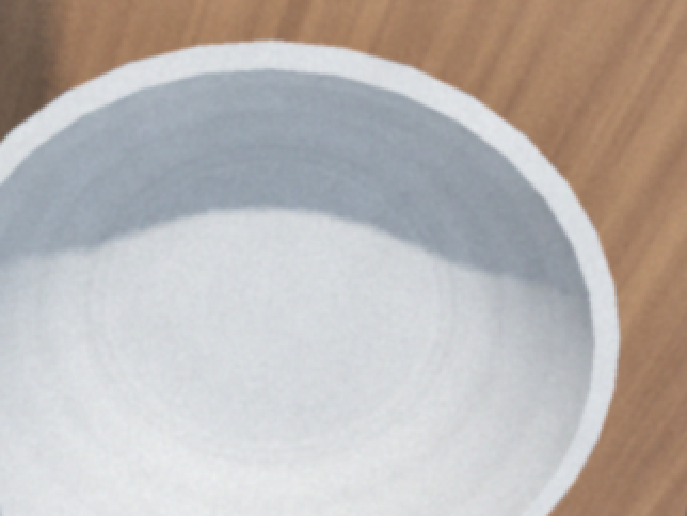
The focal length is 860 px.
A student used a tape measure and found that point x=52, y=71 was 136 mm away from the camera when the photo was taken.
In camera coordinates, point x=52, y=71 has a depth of 136 mm.
